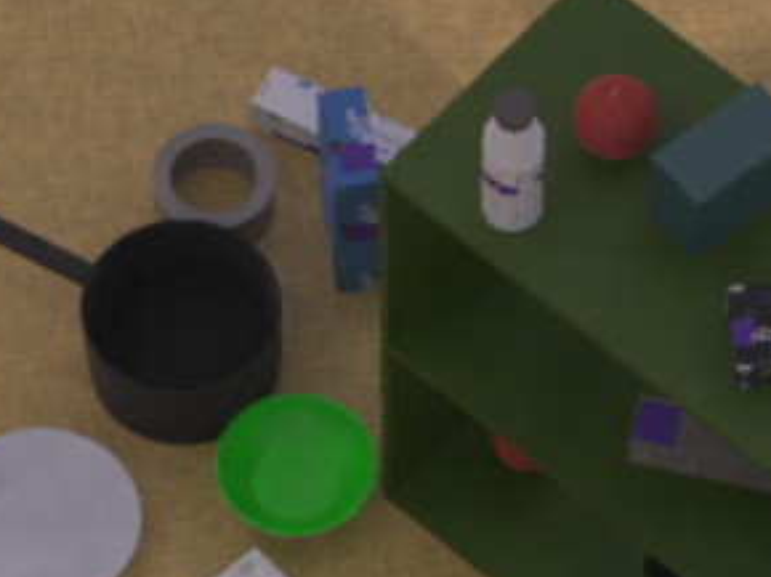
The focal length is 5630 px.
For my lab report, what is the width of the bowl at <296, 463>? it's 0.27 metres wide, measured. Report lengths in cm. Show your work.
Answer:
Actual size: about 27.0 cm (from the question)
No estimate is needed, so the answer is 27.0 cm.
